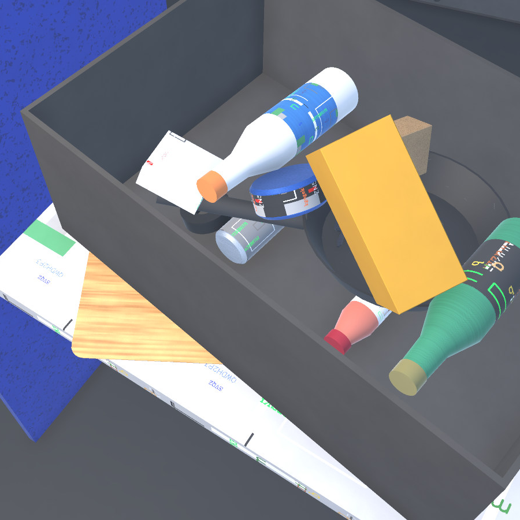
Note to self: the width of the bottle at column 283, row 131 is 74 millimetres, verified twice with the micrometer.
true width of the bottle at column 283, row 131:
74 millimetres
